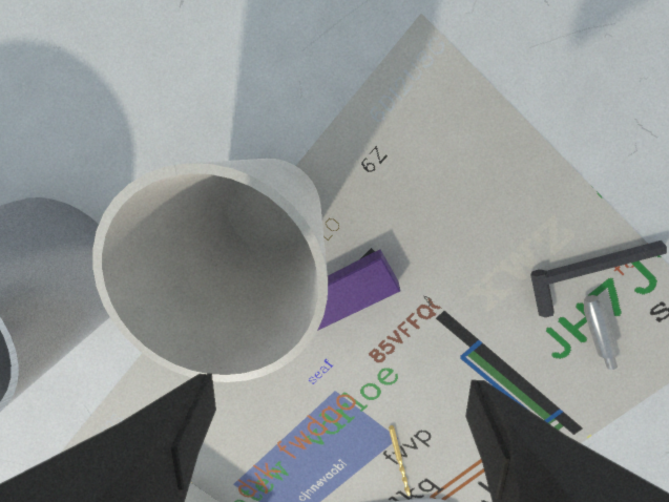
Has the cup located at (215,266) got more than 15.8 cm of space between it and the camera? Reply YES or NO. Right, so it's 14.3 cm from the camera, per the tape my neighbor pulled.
NO
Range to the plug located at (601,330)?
16.5 cm
